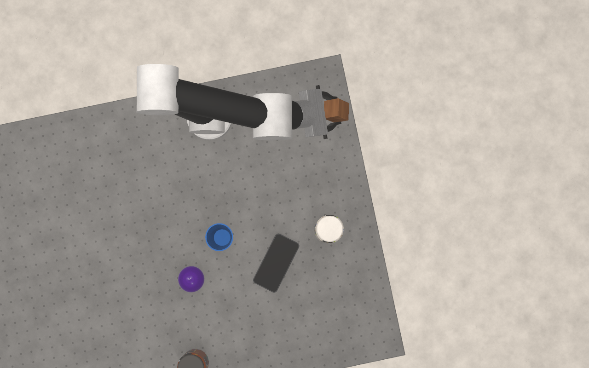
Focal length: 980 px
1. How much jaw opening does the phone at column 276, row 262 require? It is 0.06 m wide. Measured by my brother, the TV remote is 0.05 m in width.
0.06 m
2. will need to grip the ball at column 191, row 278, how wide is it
approx. 0.06 m
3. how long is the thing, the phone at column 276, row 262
approx. 0.13 m
